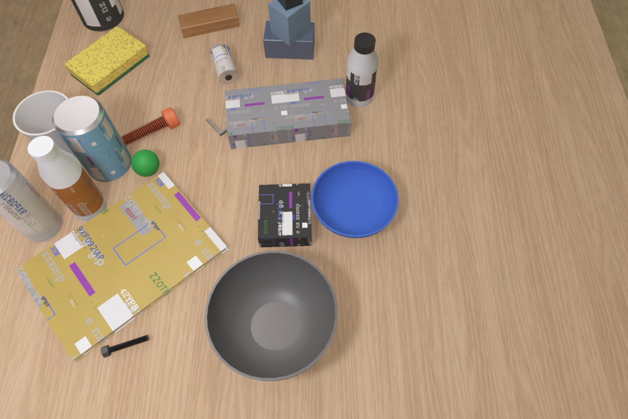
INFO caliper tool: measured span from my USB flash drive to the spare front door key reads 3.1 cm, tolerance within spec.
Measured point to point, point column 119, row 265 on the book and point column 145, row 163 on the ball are 14.9 cm apart.
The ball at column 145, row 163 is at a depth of 73.2 cm.
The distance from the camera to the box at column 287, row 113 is 77.2 cm.
